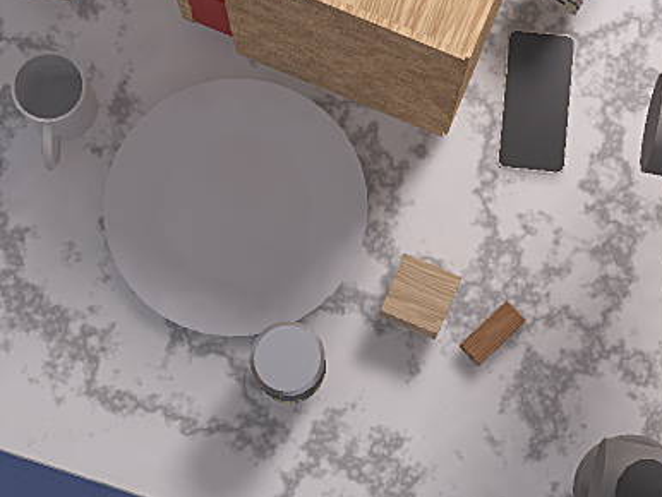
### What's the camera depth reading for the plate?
approx. 5.8 feet

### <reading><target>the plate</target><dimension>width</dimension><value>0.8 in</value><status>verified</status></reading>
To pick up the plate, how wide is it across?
About 0.8 feet, going by the photo. Is 0.8 in a typo?

